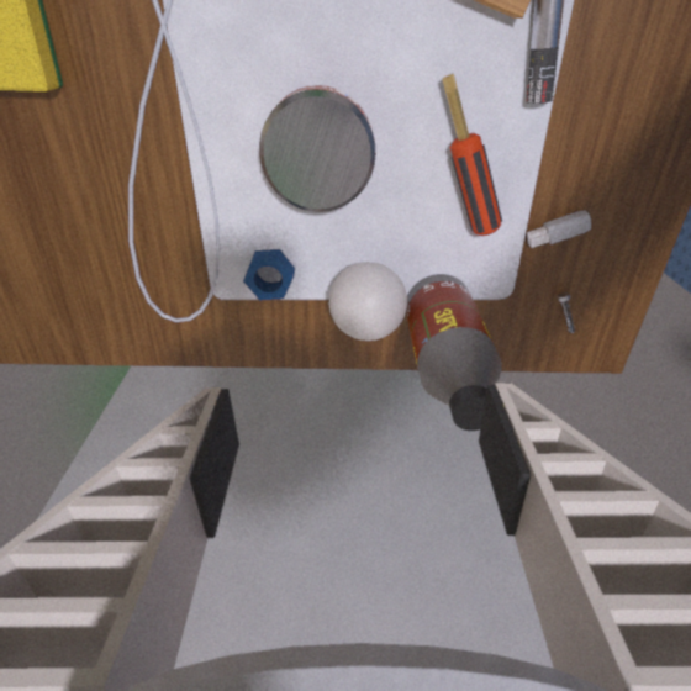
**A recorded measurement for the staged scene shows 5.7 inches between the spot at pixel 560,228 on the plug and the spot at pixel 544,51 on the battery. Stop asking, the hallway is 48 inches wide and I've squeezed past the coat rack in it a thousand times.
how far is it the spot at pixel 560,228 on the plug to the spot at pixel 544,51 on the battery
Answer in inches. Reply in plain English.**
5.7 inches

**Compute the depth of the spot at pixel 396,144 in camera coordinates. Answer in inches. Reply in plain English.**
It's 16.4 inches away.

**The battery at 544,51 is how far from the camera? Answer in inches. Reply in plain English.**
That's 14.3 inches.

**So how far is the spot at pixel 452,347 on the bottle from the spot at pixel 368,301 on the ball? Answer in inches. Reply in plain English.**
It comes to 3.3 inches.

